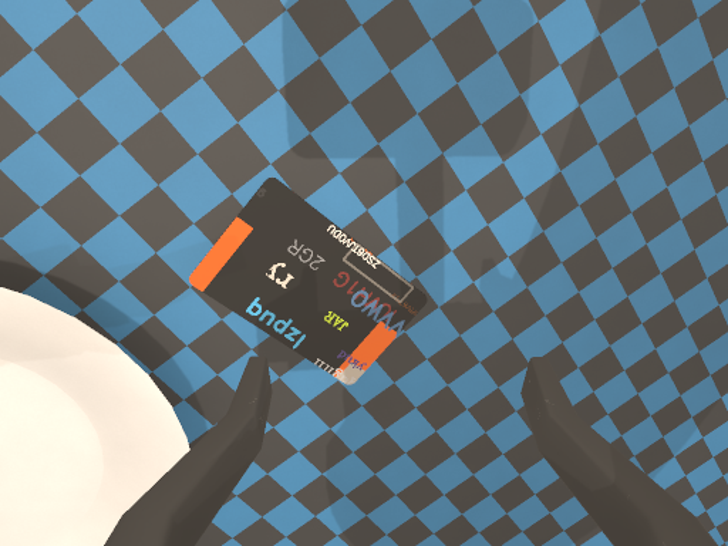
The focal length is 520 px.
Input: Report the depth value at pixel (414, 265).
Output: Approximately 0.221m.
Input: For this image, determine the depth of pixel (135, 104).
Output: Approximately 0.18m.
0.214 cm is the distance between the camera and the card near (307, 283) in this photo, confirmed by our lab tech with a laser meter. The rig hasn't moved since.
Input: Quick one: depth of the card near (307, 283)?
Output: That 0.214 cm doesn't fit this picture. I'd estimate 0.214m.
